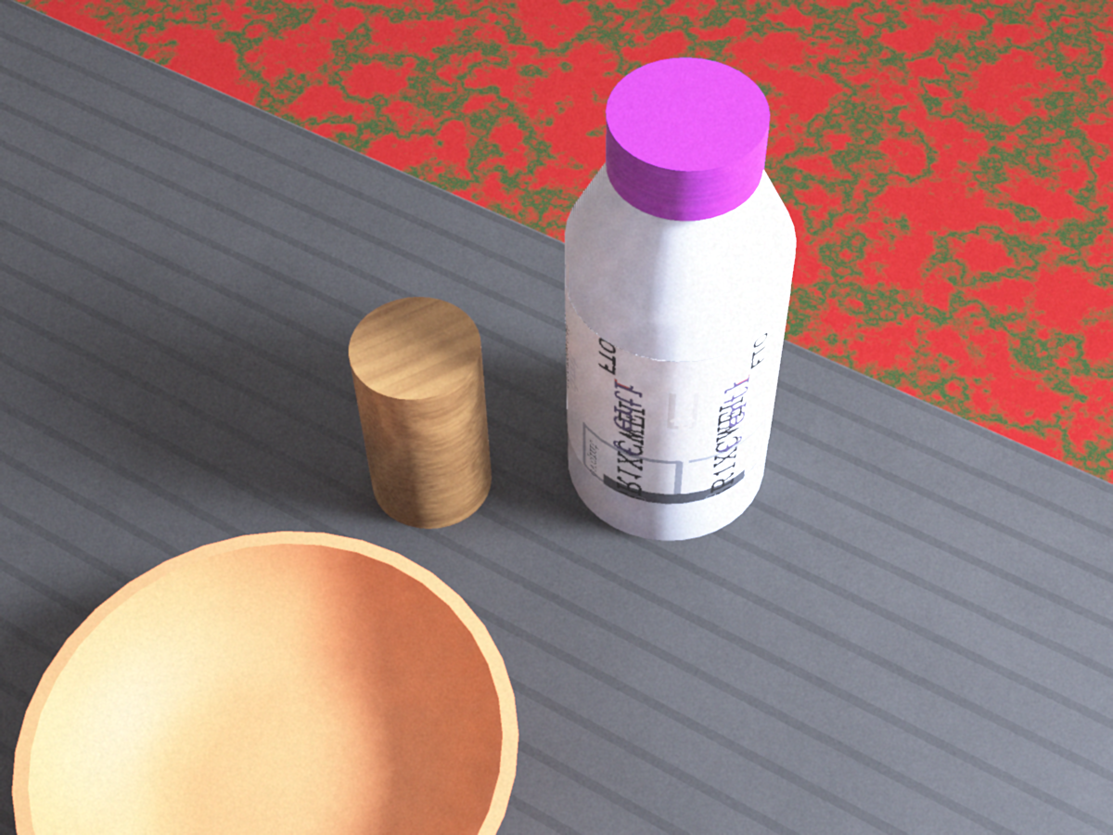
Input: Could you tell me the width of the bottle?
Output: 44 mm
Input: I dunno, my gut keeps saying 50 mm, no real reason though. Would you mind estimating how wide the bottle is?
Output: 44 mm
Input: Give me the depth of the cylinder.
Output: 352 mm
